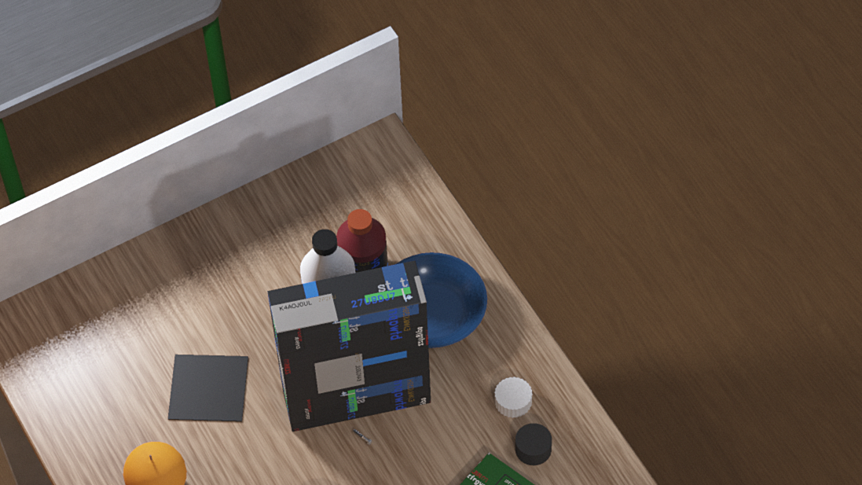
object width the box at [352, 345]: 0.18 m.
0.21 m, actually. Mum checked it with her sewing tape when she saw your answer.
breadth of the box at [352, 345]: 0.21 m.
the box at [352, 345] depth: 3.22 m.
